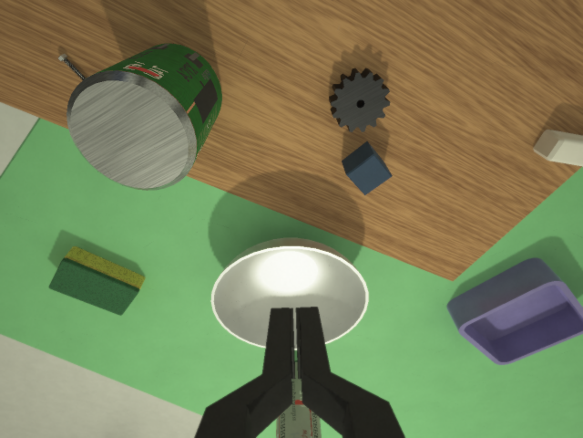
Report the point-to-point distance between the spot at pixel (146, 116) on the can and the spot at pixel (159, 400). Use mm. 2407 mm
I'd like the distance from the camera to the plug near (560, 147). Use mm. 288 mm
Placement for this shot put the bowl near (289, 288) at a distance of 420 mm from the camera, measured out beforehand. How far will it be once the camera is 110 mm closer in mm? 310 mm
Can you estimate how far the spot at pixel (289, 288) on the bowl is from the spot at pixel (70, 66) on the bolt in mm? 321 mm
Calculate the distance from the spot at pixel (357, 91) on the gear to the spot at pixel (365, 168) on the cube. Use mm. 66 mm
